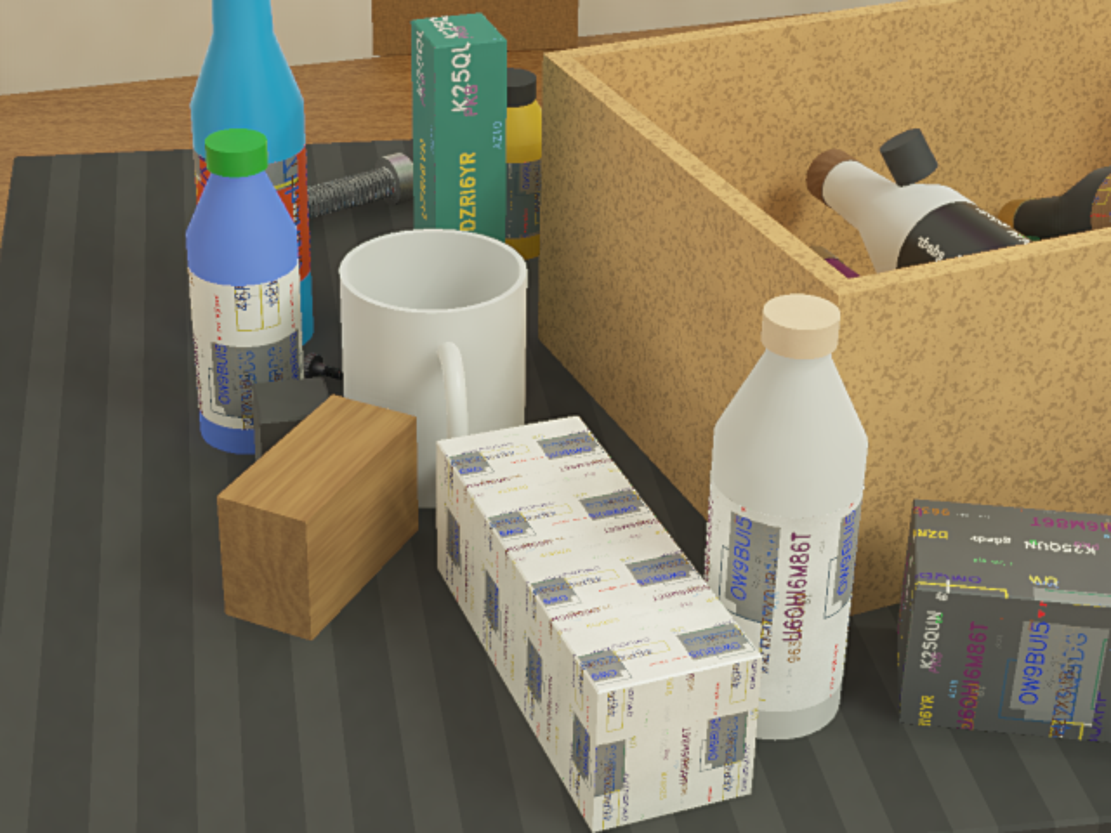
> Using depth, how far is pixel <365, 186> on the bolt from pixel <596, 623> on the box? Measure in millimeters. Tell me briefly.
About 547 mm, straight-line.
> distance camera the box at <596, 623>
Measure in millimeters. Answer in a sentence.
It's roughly 850 mm from the lens.
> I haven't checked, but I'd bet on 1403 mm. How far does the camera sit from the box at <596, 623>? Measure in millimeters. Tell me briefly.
Close to 850 mm.
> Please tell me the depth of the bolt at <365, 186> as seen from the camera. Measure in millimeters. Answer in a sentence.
It's 1329 mm away.
